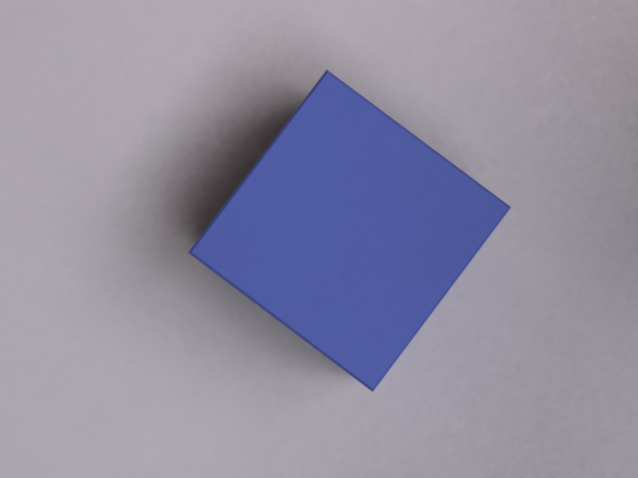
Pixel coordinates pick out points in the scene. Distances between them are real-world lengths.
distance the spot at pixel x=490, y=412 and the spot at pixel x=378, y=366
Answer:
0.068 m
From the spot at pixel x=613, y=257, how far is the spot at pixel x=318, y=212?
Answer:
0.103 m
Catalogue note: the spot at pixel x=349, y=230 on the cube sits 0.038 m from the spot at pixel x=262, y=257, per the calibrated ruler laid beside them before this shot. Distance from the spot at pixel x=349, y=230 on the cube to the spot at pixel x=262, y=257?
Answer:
0.038 m
